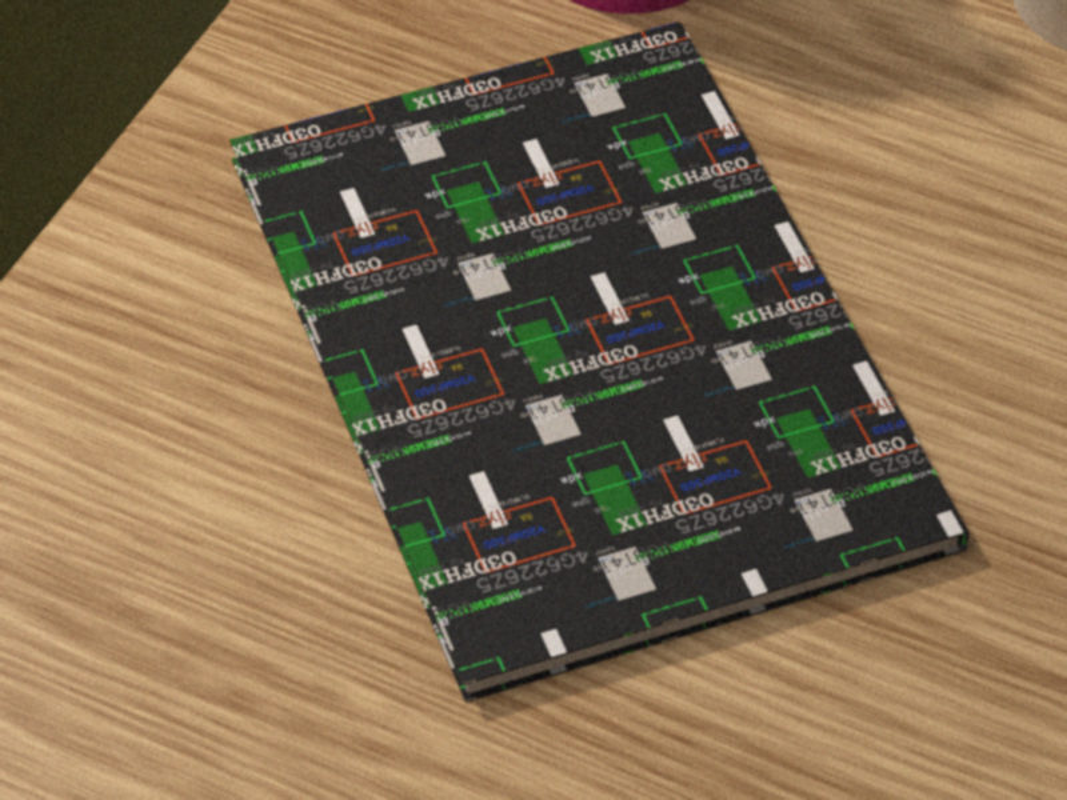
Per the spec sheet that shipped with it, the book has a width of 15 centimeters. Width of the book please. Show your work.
Real size = 15.0 cm (from the question)
There's nothing to calculate: the width is 15.0 cm.
